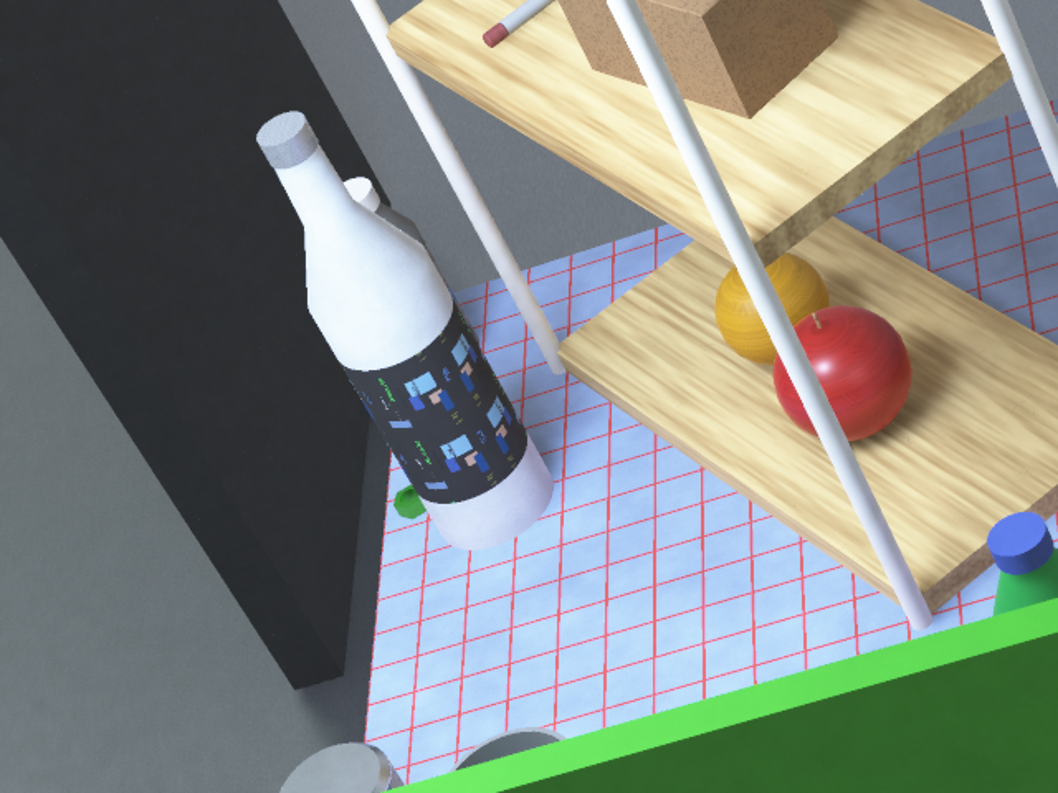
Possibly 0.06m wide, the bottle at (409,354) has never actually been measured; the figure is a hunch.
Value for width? 0.07m
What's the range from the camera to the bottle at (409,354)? 2.06m
